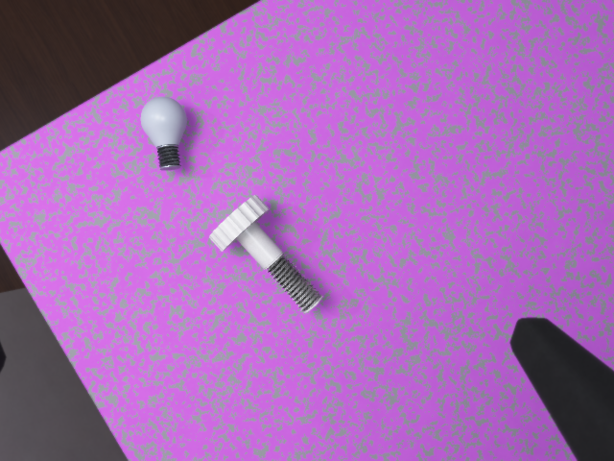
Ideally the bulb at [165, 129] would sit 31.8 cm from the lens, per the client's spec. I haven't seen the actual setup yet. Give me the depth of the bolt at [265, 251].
35.4 cm.

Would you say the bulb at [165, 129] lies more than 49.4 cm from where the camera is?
No.

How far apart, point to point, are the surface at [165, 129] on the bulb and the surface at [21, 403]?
72 cm.

